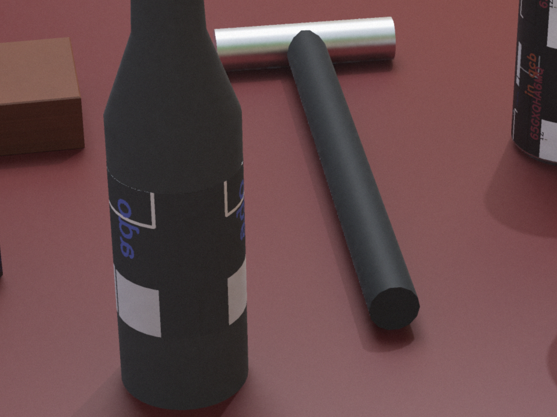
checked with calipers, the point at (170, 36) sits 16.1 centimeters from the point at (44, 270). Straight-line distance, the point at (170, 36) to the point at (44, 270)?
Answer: Using the given value, 16.1 centimeters.
